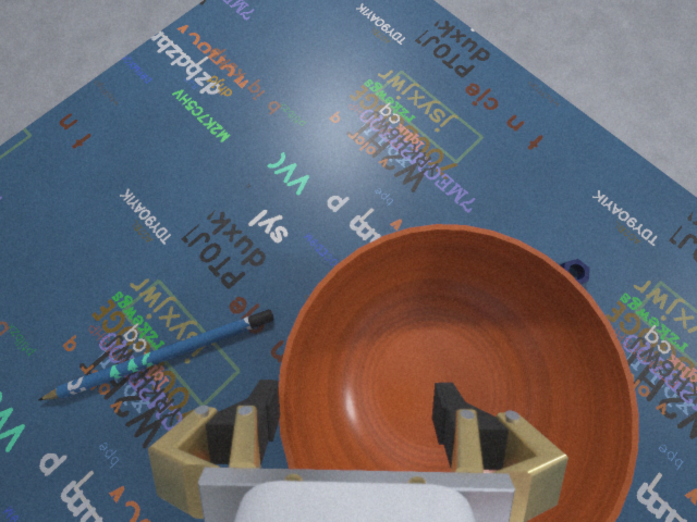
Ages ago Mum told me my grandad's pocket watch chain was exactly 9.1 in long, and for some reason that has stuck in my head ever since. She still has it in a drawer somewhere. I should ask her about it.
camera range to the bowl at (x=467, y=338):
9.7 in
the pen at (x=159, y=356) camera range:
9.4 in
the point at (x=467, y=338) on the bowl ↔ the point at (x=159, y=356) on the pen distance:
7.6 in
